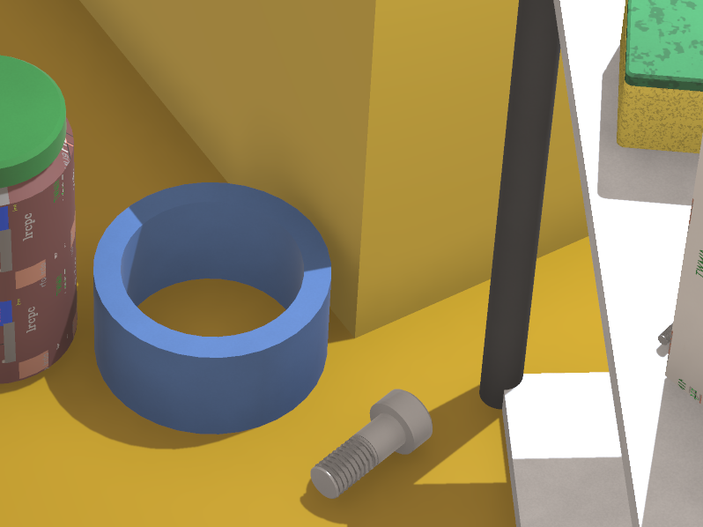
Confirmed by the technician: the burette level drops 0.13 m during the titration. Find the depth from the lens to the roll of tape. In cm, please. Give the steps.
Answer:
Real size ≈ 9.7 cm
Opposite edges: (93, 308), (329, 308)
Apparent size = 329 - 93 = 236 px
Focal length ≈ 3630 px
Distance from the camera = focal length × real size / apparent size = 3630 × 9.7 / 236 = 149.2 cm
